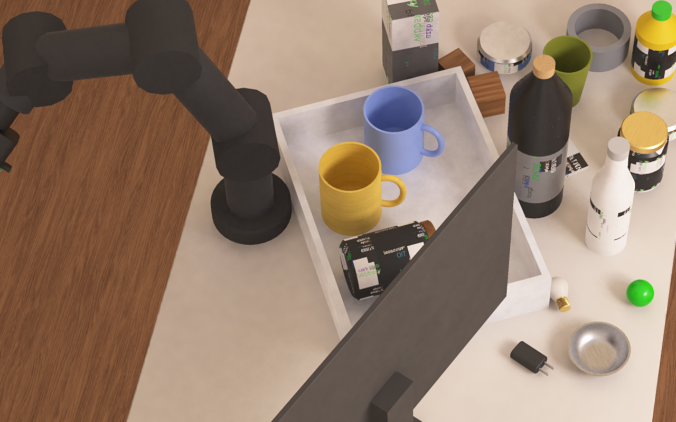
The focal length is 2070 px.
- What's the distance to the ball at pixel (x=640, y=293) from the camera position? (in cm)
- Close to 293 centimetres.
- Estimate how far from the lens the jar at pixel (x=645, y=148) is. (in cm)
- Around 298 centimetres.
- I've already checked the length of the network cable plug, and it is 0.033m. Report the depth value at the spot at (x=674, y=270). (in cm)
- Depth: 406 centimetres.
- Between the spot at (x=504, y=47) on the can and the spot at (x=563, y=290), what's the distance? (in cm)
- Around 44 centimetres, point to point.
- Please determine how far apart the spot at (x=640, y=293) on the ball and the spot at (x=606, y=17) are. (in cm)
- Estimated: 51 centimetres.
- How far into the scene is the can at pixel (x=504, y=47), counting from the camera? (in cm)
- I'd say 319 centimetres.
